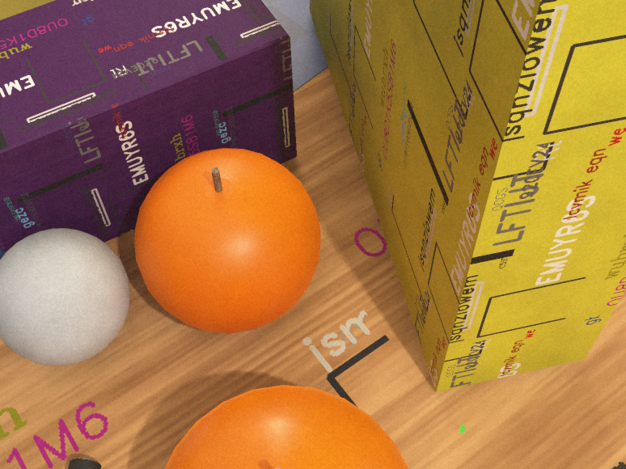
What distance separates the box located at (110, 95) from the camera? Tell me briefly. The depth at the box located at (110, 95) is 275 millimetres.
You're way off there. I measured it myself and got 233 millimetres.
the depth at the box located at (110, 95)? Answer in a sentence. The range from the camera to the box located at (110, 95) is 233 millimetres.
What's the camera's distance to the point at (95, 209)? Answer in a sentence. In camera coordinates, the point at (95, 209) has a depth of 260 millimetres.
